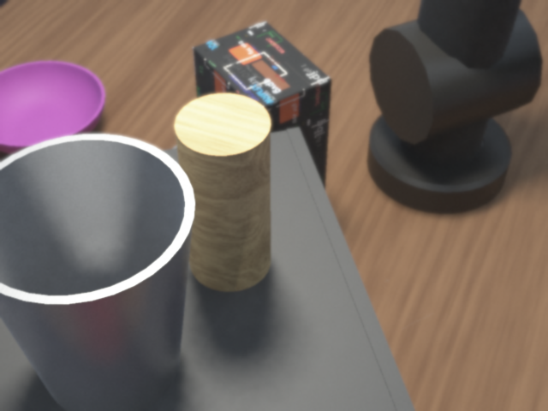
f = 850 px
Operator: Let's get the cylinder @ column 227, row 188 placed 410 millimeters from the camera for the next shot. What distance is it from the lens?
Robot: 348 millimeters
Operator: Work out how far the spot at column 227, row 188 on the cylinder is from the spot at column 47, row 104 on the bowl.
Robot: 552 millimeters
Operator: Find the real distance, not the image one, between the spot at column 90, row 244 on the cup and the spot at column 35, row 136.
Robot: 489 millimeters
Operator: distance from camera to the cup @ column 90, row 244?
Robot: 360 millimeters
